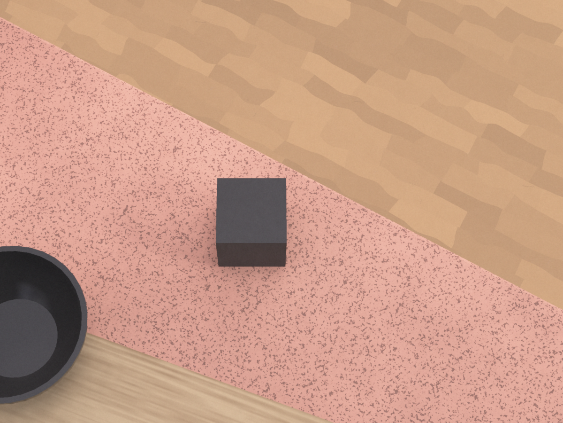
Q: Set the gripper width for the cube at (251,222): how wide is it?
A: 3.7 cm.
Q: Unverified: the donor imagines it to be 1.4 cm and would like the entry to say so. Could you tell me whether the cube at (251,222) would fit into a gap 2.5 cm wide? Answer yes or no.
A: No.
